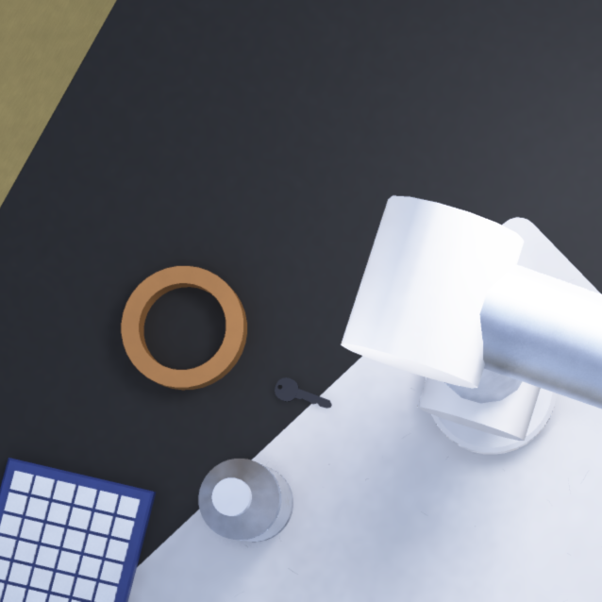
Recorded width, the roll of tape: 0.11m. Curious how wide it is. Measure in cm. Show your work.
Actual size = 11.0 cm (from the question)
So the width is 11.0 cm.
